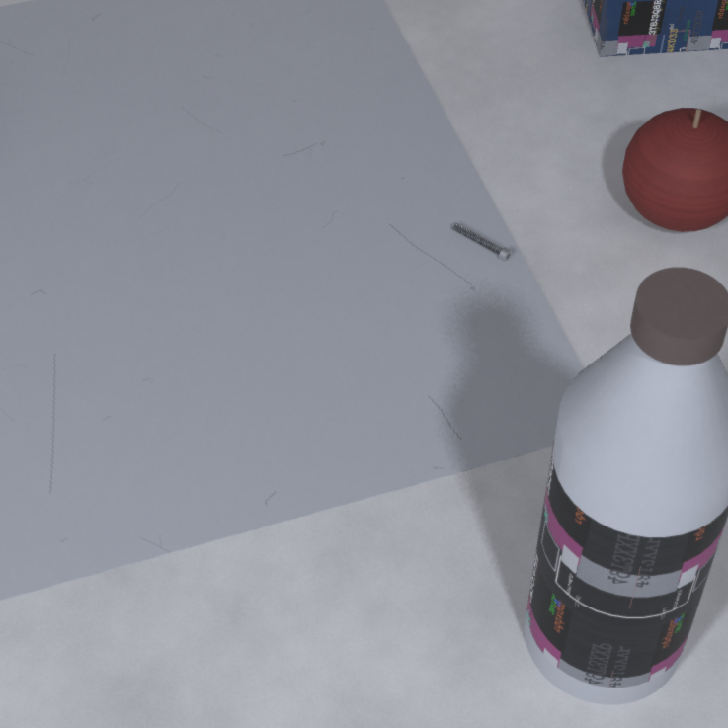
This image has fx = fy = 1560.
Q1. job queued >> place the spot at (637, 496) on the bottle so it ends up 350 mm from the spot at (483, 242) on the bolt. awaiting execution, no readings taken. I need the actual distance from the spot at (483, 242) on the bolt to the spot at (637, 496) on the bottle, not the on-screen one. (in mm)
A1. Approx. 288 mm

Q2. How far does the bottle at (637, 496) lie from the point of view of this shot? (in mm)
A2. Approx. 512 mm

